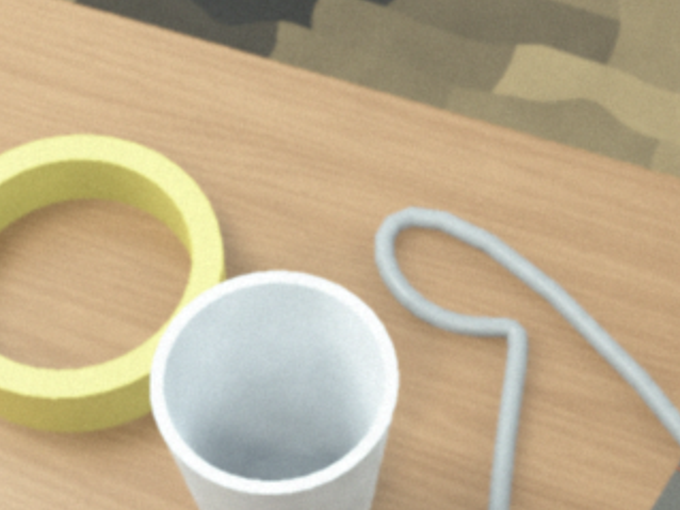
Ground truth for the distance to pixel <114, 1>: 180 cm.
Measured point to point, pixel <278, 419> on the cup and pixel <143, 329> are 7 cm apart.
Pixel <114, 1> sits 180 cm from the camera.
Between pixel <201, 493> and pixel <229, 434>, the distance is 6 cm.
